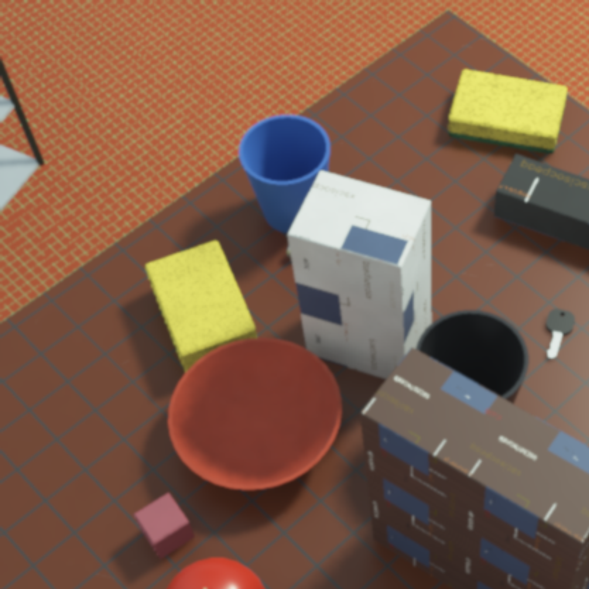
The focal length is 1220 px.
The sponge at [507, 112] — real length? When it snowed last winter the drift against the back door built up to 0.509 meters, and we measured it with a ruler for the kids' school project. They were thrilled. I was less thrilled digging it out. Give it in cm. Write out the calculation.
Depth ≈ 112.4 cm
Opposite edges: (454, 103), (560, 120)
Apparent size = √((560 - 454)² + (120 - 103)²) = 107 px
Real size = depth × apparent size / focal length = 112.4 × 107 / 1220 = 9.9 cm
